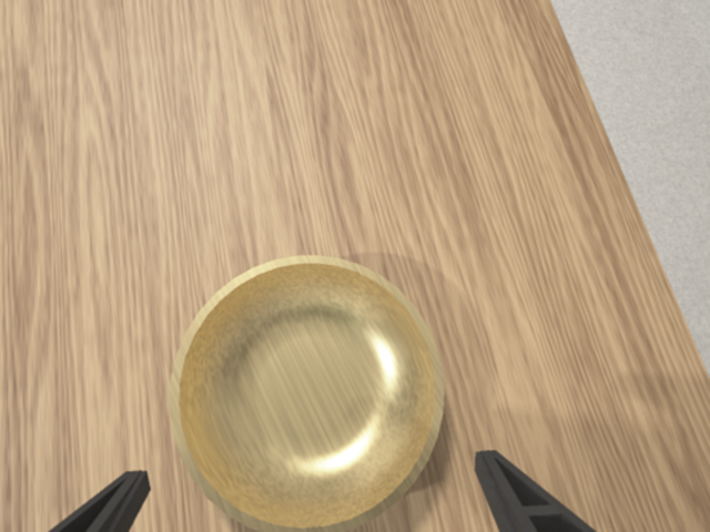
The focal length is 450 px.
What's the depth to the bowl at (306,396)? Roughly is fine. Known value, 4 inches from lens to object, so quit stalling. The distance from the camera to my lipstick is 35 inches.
4 inches
